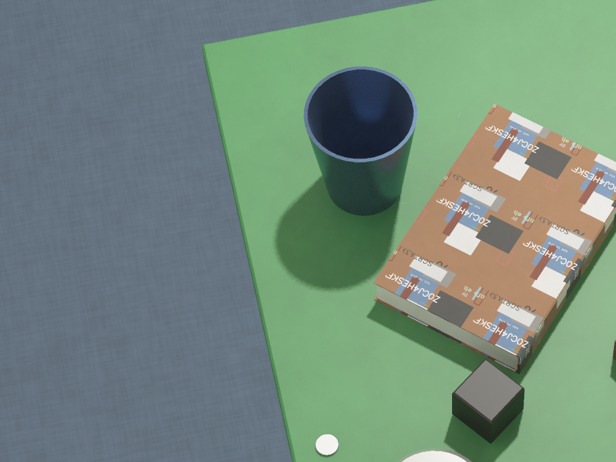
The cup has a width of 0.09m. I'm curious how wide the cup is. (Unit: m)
0.09m
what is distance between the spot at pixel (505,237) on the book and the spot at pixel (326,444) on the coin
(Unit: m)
0.23m
